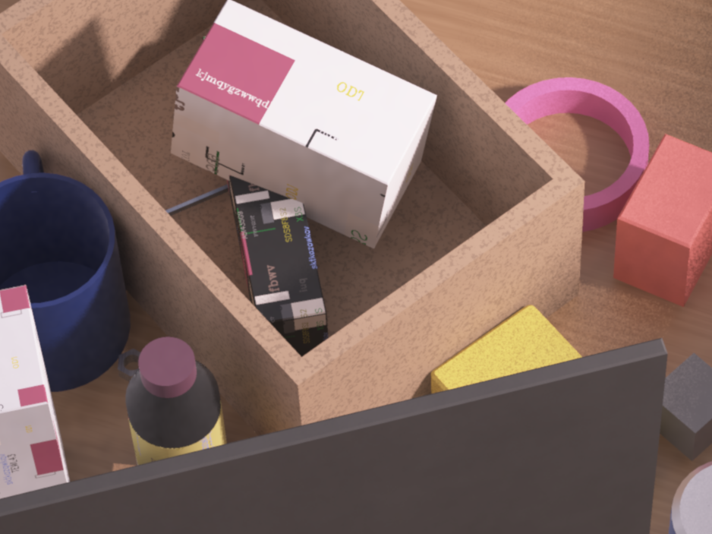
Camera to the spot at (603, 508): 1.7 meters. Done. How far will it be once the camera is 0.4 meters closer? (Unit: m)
That would be 1.3 meters.
